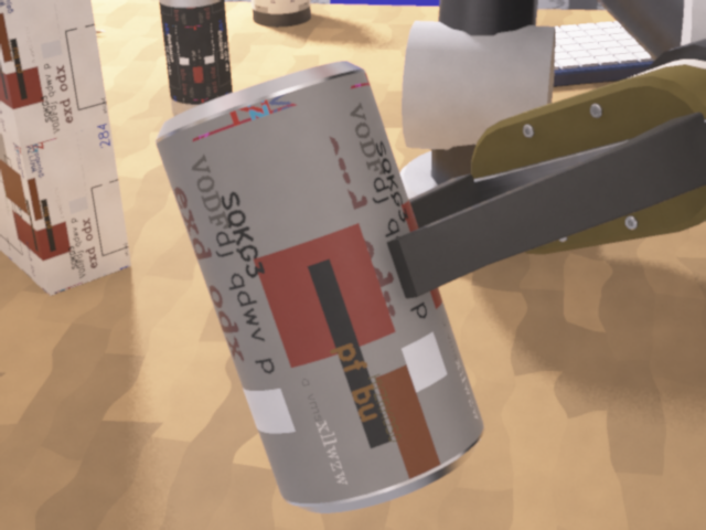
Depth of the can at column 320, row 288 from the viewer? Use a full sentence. The camera sees the can at column 320, row 288 at a depth of 0.298 m.
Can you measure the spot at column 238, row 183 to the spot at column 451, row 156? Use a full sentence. Going straight from the spot at column 238, row 183 to the spot at column 451, row 156 covers 0.442 m.
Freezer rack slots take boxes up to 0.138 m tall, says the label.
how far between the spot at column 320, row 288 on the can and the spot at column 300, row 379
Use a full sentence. The direct distance between the spot at column 320, row 288 on the can and the spot at column 300, row 379 works out to 0.026 m.
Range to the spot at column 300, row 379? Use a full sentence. The distance between the lens and the spot at column 300, row 379 is 0.303 m.
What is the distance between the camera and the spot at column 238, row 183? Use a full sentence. Along the camera's viewing axis, the spot at column 238, row 183 is 0.296 m out.
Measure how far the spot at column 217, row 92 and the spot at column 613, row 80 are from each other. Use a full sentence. Going straight from the spot at column 217, row 92 to the spot at column 613, row 80 covers 0.363 m.
